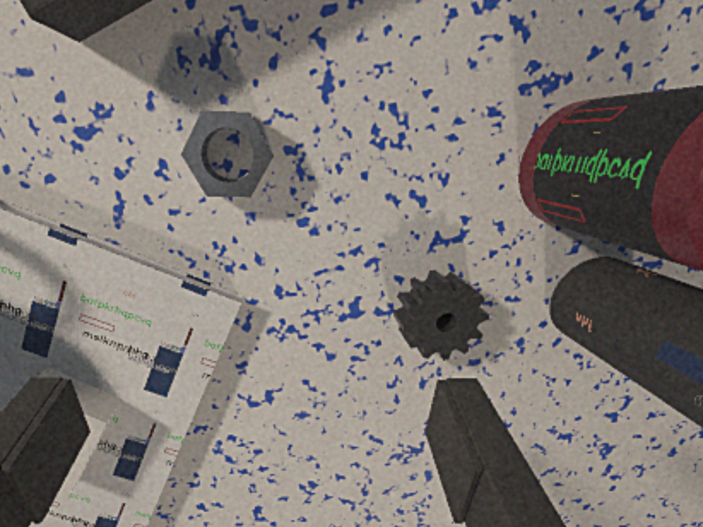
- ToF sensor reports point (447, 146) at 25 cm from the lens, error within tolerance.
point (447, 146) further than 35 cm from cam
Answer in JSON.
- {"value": false}
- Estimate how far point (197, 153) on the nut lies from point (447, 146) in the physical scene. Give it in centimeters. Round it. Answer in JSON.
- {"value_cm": 13}
